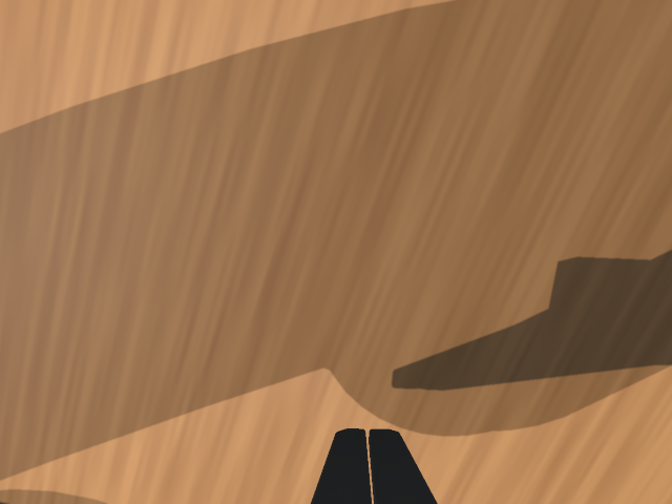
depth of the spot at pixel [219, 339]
153 millimeters.

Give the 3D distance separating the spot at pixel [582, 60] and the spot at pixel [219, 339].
110 millimeters.

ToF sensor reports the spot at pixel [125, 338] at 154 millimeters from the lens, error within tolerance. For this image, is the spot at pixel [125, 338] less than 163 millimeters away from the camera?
Yes.

